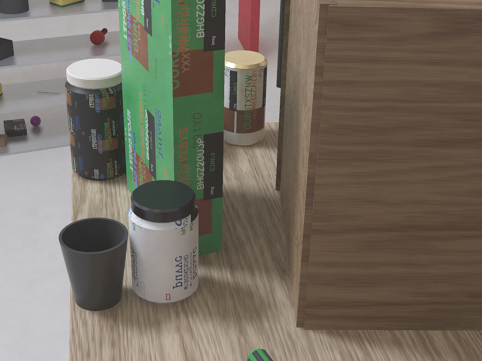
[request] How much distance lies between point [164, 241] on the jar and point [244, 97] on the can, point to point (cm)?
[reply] The straight-line distance between point [164, 241] on the jar and point [244, 97] on the can is 38cm.
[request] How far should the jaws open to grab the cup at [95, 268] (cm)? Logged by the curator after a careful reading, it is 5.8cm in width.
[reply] The physical width of the cup at [95, 268] comes out to 5.8cm.
